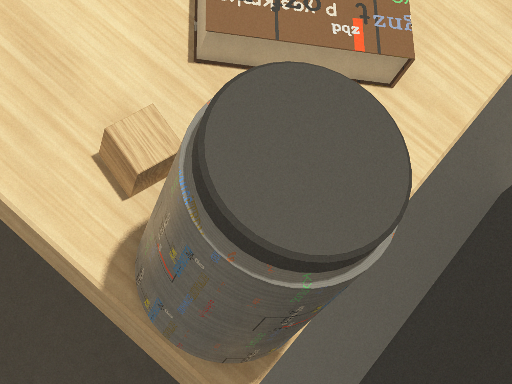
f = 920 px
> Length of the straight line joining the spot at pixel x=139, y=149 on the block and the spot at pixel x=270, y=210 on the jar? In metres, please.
I'd say 0.14 m.
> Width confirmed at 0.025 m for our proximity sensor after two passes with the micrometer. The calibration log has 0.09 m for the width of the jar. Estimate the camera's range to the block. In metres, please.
It's 0.47 m away.
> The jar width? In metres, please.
0.09 m
